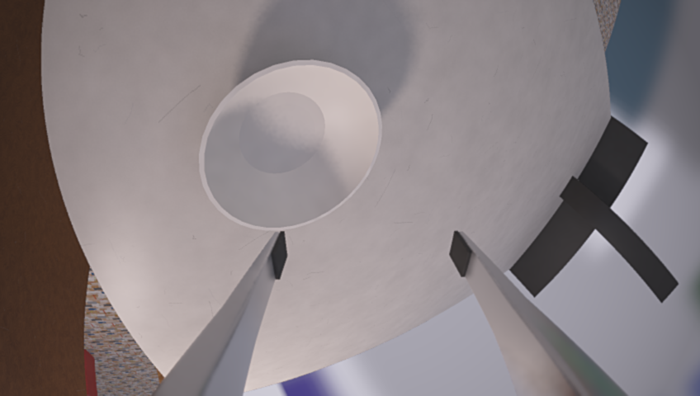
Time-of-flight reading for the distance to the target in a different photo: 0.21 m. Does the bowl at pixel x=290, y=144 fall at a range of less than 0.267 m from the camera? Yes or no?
yes
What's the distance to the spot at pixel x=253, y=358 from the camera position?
around 0.436 m
